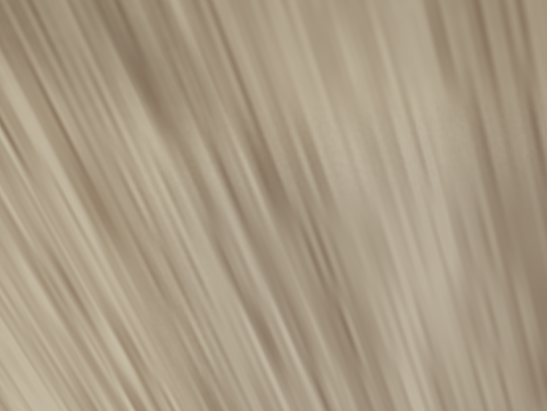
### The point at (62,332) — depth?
Somewhere near 16.1cm.

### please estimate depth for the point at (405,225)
Depth: 13.3cm.

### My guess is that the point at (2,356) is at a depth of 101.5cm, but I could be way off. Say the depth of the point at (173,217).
Around 14cm.

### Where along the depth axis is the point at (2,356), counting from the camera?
I'd estimate 16.8cm.

